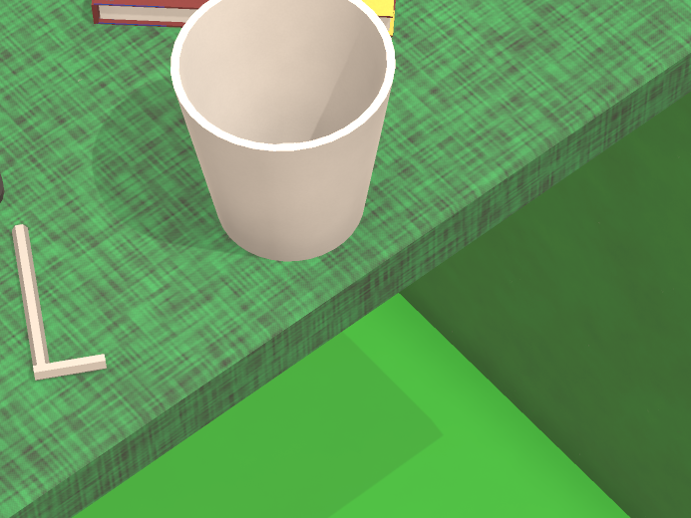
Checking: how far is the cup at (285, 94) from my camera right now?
1.114 meters

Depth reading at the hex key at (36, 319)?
1.085 meters

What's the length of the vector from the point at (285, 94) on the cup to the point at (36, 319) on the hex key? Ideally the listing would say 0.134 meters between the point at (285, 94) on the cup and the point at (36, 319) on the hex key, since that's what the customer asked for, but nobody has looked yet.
0.125 meters

